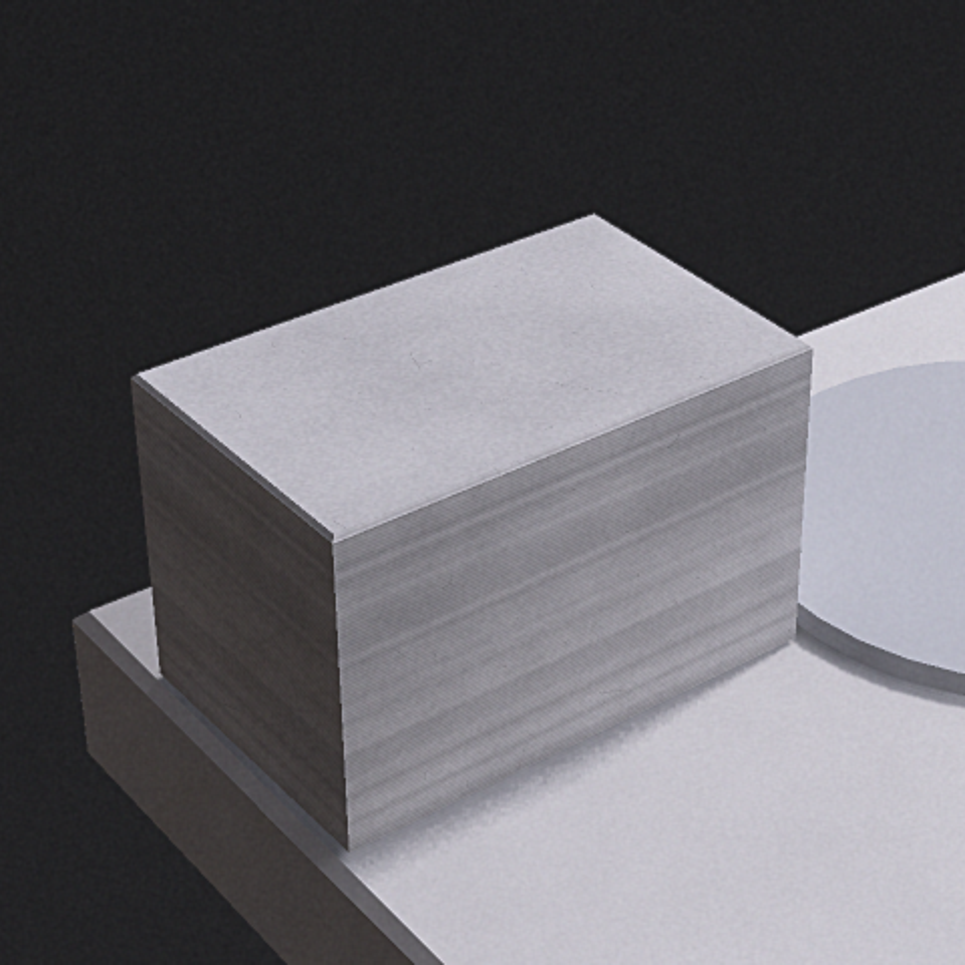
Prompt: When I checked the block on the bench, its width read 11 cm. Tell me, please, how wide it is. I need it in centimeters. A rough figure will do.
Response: 11 cm

